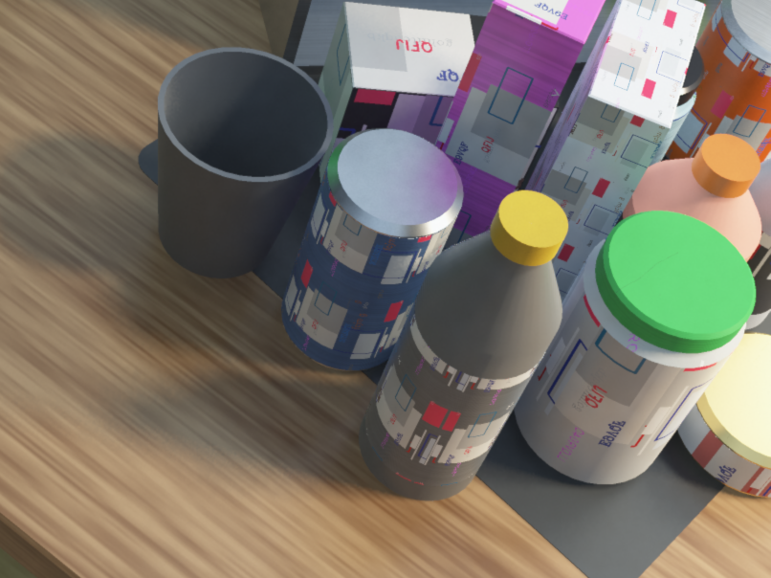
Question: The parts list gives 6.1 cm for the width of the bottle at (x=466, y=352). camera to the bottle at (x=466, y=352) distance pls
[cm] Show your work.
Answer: Actual span = 6.1 cm (as stated)
Edge pixels: (410, 310), (530, 377)
Span in pixels = sqrt((530 - 410)**2 + (377 - 310)**2) = 137 px
Focal length ~ 1670 px
Depth = focal length * actual span / span in pixels = 1670 * 6.1 / 137 = 74.4 cm
